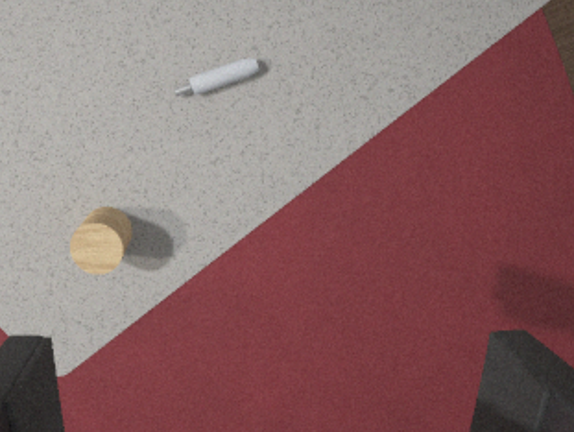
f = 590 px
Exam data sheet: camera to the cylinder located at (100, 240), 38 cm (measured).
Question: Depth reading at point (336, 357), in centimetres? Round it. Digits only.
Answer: 47

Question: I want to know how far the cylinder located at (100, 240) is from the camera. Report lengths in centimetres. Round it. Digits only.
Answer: 38

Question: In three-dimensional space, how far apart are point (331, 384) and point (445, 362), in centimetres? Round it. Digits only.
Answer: 10

